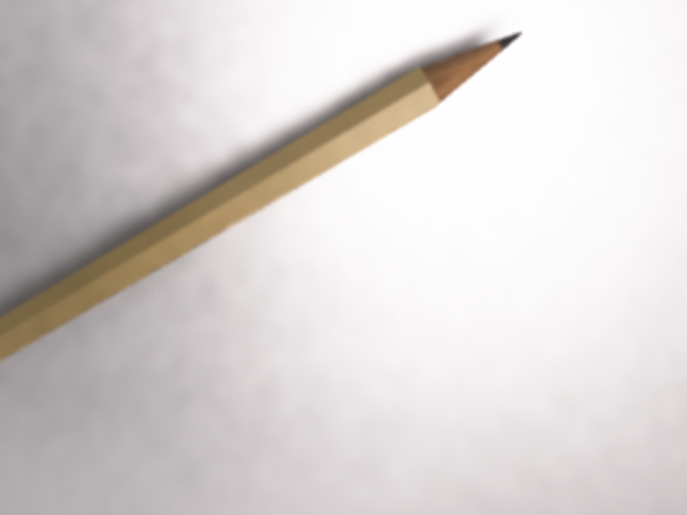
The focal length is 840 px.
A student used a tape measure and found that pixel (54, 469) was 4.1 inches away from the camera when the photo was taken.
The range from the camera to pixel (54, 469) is 4.1 inches.
